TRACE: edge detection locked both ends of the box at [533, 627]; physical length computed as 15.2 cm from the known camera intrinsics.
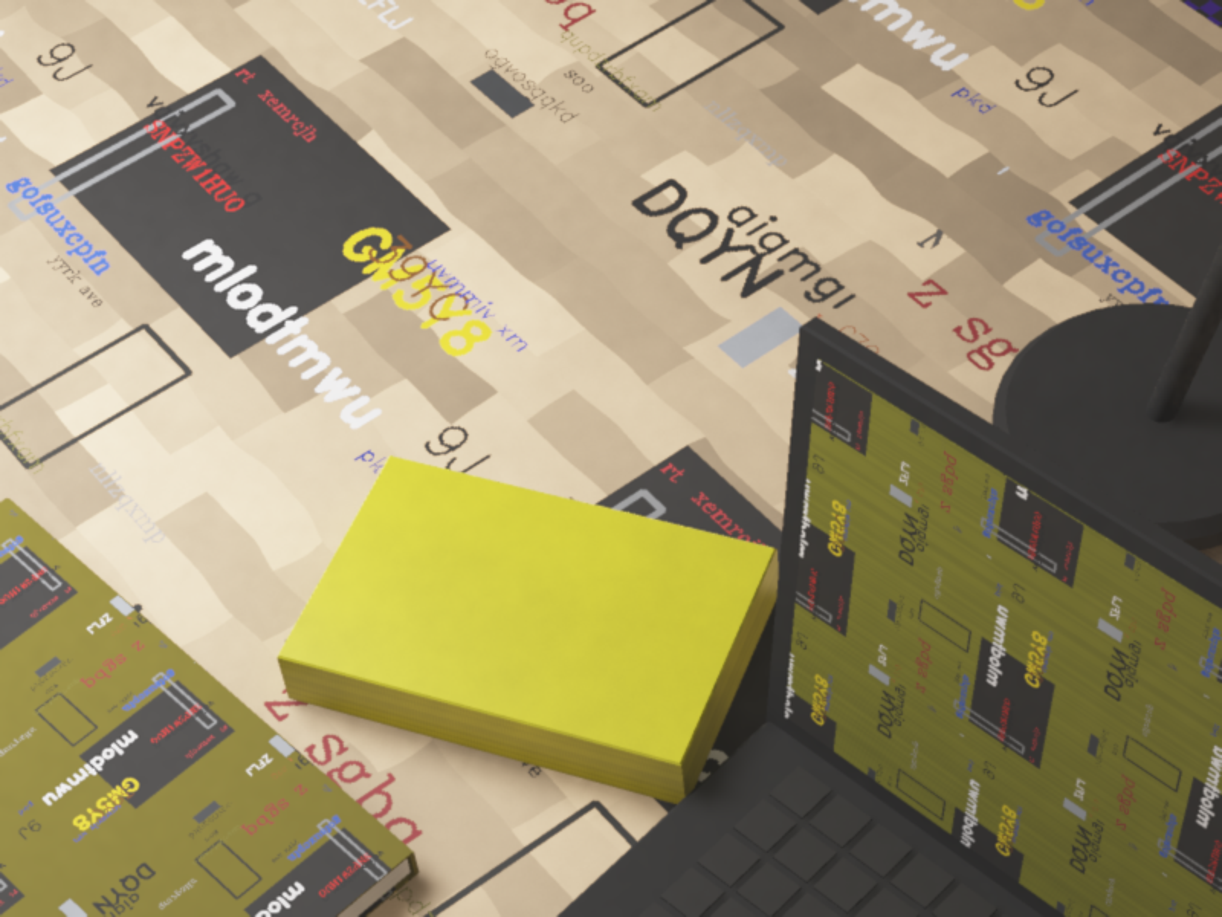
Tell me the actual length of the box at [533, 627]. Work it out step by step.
Real size ≈ 15.2 cm (as stated)
There's nothing to calculate: the length is 15.2 cm.
